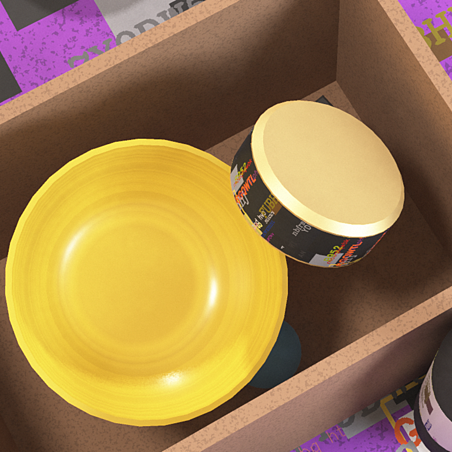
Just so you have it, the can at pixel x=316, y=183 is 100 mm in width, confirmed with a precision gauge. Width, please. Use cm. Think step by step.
Real size = 10.0 cm (from the question)
No estimate is needed, so the answer is 10.0 cm.
